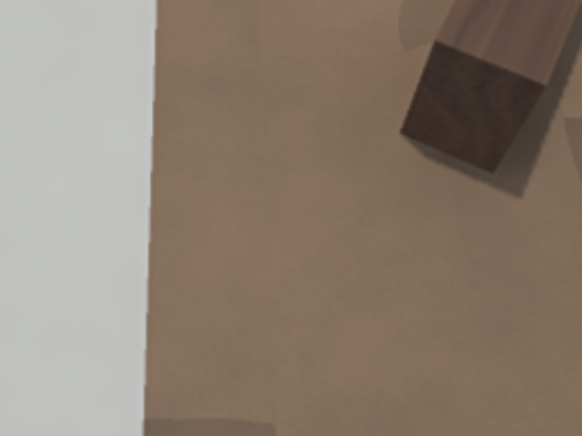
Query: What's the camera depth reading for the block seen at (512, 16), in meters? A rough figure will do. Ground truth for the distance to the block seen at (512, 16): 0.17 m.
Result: 0.17
